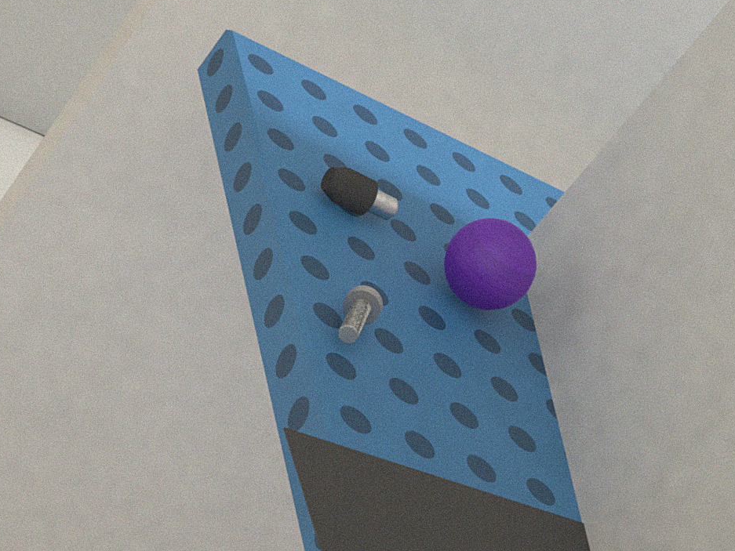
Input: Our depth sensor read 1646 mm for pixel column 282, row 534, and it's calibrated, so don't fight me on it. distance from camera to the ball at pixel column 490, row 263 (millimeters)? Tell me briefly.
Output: The camera is 1110 mm from the ball at pixel column 490, row 263.
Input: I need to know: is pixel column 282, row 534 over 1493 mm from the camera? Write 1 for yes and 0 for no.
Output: 1
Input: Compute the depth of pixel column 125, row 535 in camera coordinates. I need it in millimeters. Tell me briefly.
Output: 1613 mm.
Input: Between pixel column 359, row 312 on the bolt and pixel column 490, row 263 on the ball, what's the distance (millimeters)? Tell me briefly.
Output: It comes to 113 mm.
